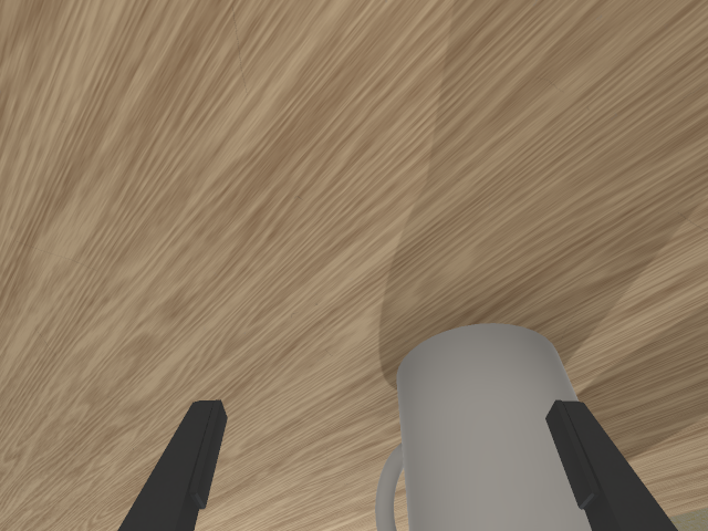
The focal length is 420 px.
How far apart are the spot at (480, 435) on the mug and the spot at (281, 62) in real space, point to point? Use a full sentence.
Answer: The spot at (480, 435) on the mug and the spot at (281, 62) are 5.6 inches apart.
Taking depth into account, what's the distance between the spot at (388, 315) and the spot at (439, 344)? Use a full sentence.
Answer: Going straight from the spot at (388, 315) to the spot at (439, 344) covers 1.1 inches.
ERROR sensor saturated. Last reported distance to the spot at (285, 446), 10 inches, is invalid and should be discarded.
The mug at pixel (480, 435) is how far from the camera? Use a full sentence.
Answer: The mug at pixel (480, 435) sits 6.2 inches from the camera.
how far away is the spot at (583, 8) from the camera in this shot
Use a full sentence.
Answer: The distance from the camera to the spot at (583, 8) is 4.4 inches.
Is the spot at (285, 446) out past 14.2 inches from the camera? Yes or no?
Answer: no
